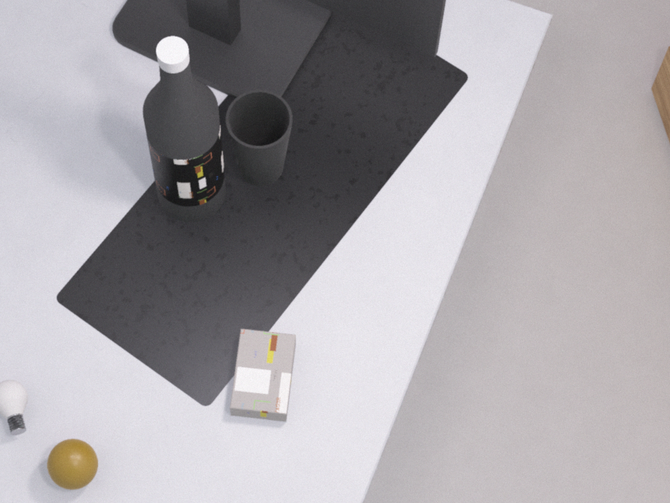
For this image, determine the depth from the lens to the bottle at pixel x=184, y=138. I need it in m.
Its depth is about 1.55 m.
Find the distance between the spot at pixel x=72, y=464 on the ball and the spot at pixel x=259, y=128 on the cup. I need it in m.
Close to 0.42 m.
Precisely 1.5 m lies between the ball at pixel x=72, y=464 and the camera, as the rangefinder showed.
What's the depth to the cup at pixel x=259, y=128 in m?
Depth: 1.66 m.
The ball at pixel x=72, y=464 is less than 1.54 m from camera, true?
Yes.
